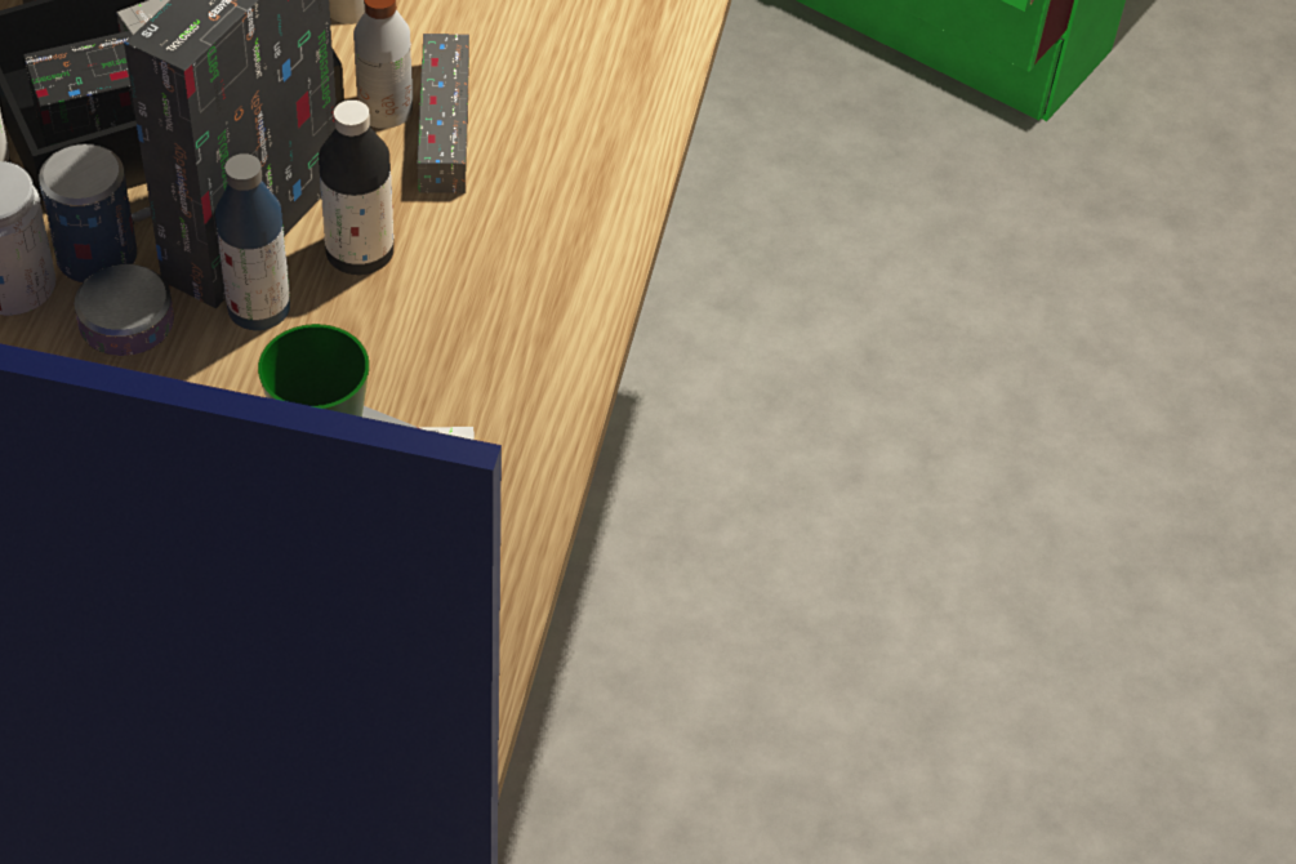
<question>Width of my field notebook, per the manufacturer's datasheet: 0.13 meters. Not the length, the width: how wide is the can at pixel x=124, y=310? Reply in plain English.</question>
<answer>roughly 0.08 meters</answer>
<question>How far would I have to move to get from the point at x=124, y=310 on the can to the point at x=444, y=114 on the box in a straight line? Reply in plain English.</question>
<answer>About 0.37 meters, straight-line.</answer>
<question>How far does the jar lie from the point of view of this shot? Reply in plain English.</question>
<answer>Maybe 2.05 meters.</answer>
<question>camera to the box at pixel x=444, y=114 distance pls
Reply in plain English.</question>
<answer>I'd say 2.23 meters.</answer>
